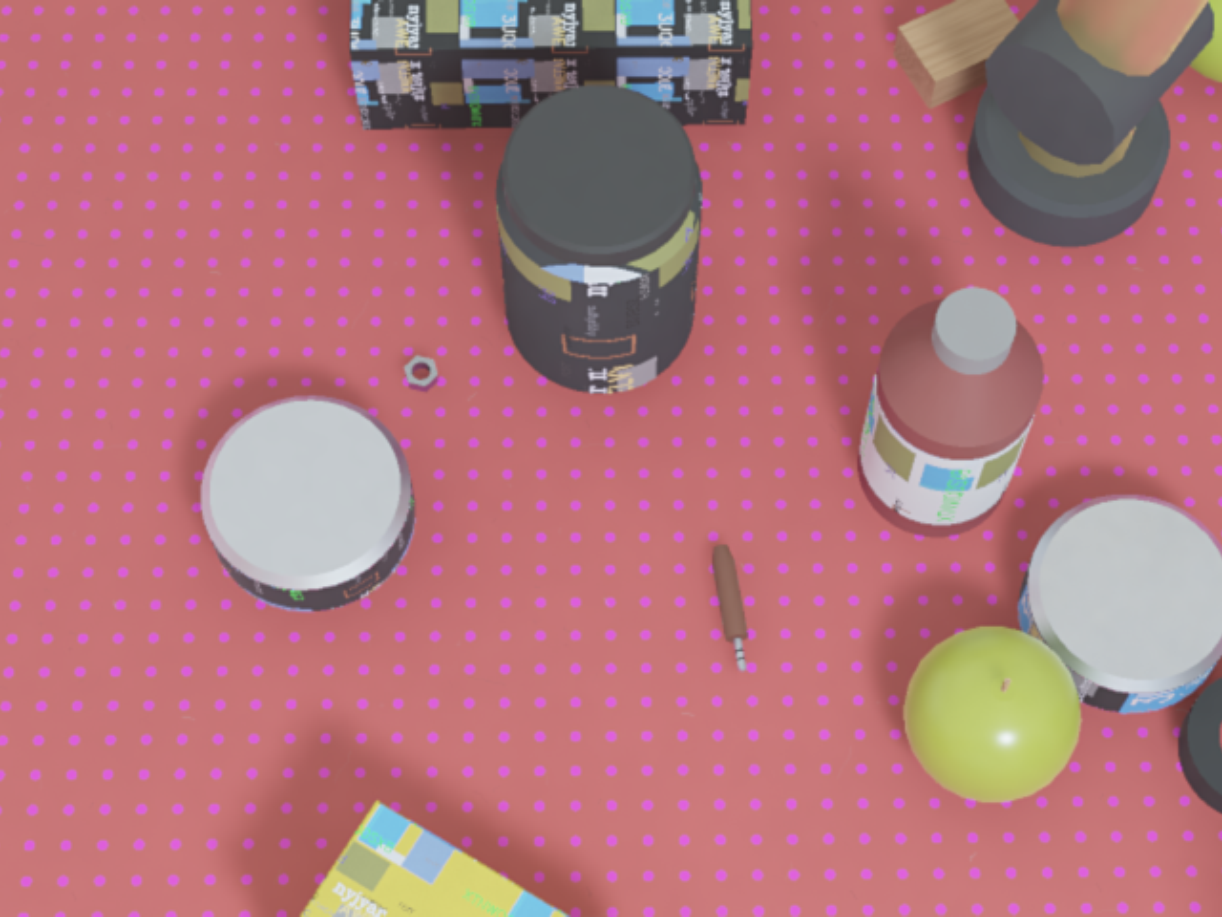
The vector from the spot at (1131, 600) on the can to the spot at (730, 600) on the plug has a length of 0.16 m.
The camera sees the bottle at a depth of 0.96 m.
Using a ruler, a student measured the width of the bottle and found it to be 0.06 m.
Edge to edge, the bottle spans 0.06 m.
